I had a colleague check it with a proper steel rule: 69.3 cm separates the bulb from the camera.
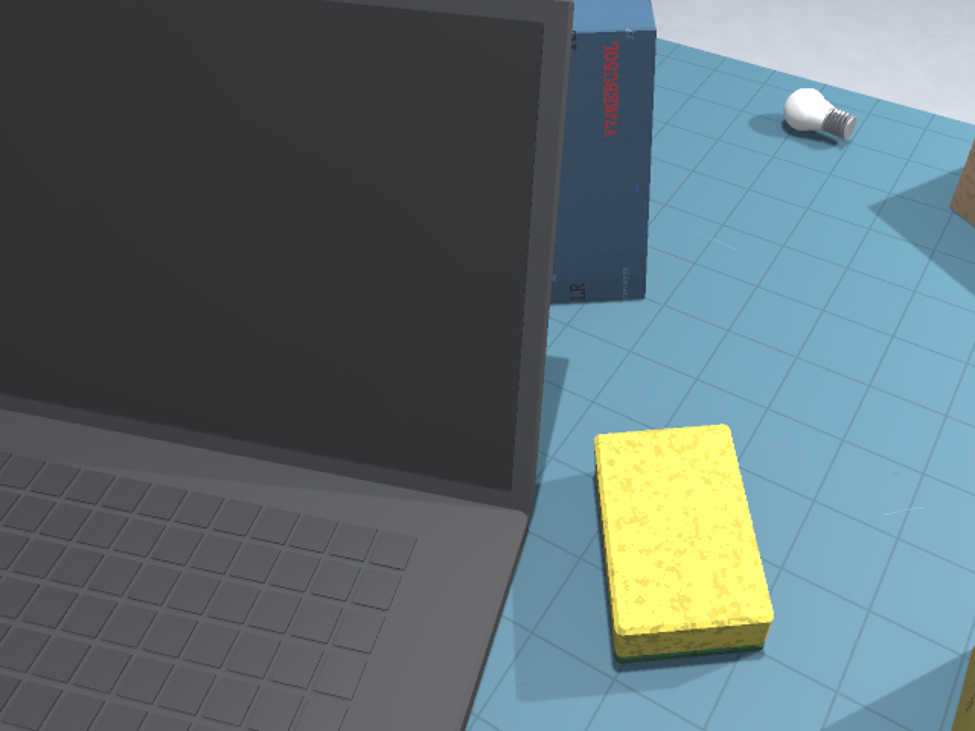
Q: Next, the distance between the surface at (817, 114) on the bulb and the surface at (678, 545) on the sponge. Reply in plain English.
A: I get 41.7 cm.
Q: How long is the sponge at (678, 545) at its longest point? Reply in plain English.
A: It's 11.9 cm long.
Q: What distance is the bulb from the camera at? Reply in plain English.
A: It's 69.3 cm.
